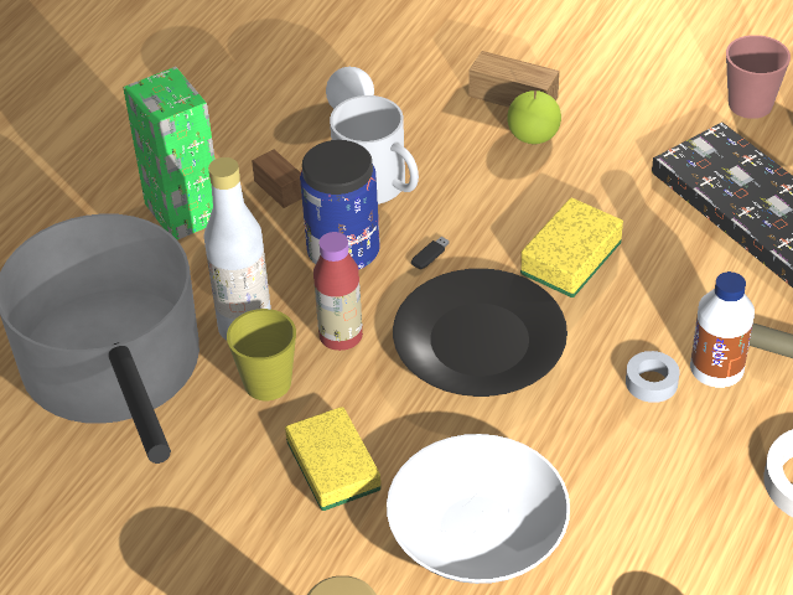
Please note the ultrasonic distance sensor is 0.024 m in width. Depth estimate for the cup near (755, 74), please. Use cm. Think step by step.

Real size ~ 6.5 cm
Edges: (727, 76), (783, 76)
Apparent size = 783 - 727 = 56 px
Focal length ~ 1690 px
Depth = focal length * real size / apparent size = 1690 * 6.5 / 56 = 196.2 cm
